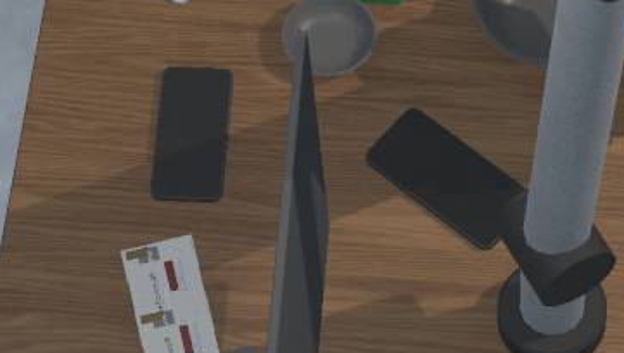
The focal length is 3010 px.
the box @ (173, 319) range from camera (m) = 2.78
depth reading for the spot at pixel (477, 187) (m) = 2.89
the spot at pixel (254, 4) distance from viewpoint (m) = 3.01
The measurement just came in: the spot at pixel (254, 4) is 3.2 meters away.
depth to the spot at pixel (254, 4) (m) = 3.2
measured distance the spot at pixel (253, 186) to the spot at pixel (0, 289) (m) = 0.28
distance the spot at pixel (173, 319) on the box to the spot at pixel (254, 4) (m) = 0.41
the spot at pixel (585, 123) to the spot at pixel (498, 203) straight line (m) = 0.48
